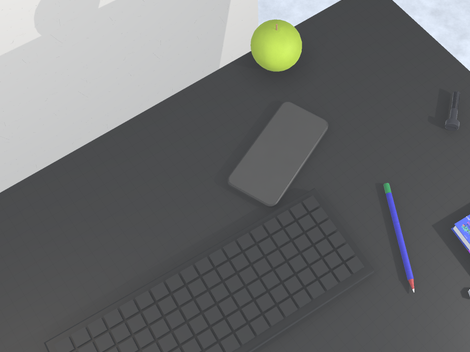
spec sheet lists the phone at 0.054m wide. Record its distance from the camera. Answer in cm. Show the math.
True span ≈ 5.4 cm (given)
Edge pixels: (256, 139), (301, 168)
Span in the image = √((301 - 256)² + (168 - 139)²) = 54 px
Focal length ≈ 590 px
Depth = focal length × true span / span in the image = 590 × 5.4 / 54 = 59.0 cm
